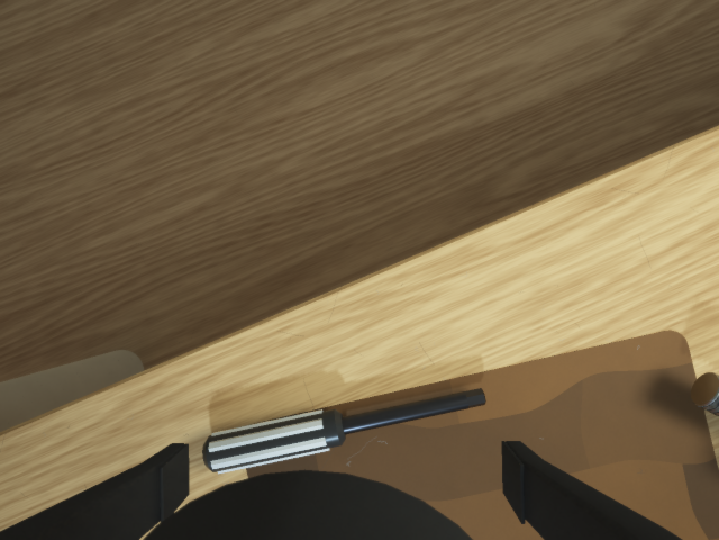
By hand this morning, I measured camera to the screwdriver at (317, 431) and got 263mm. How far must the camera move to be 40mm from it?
223mm

